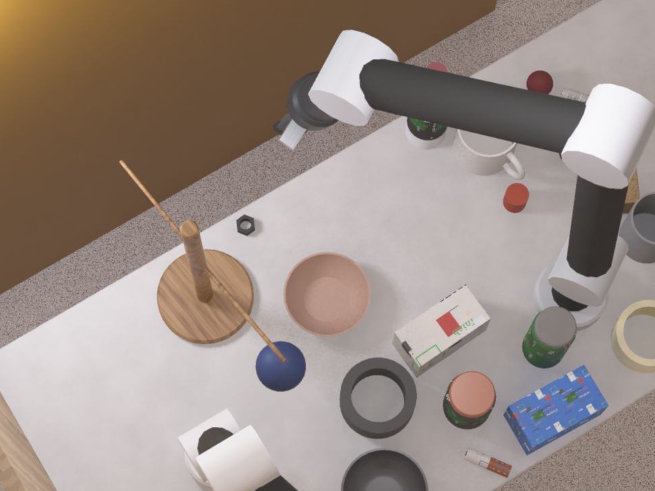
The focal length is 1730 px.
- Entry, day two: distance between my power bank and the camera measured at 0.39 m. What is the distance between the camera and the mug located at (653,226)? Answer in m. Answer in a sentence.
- The distance from the camera to the mug located at (653,226) is 2.51 m.
